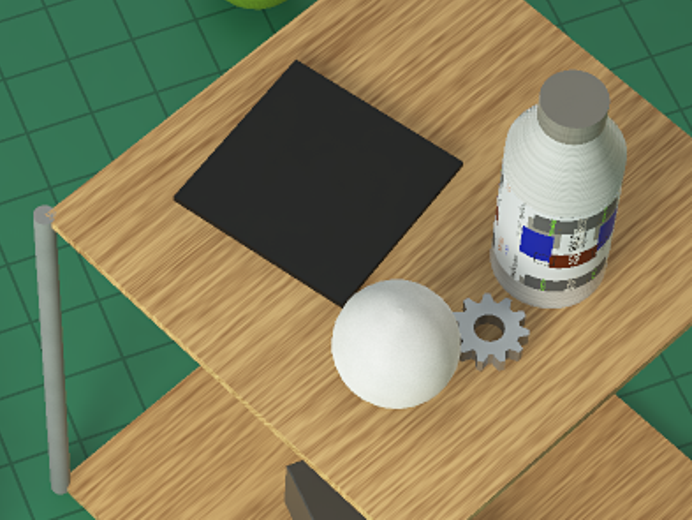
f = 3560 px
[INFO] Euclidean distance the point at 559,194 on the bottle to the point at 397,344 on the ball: 10 centimetres
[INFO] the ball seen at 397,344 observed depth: 154 centimetres
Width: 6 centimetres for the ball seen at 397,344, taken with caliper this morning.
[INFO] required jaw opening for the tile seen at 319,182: 10 centimetres
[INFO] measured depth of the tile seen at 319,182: 179 centimetres
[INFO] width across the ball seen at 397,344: 6 centimetres
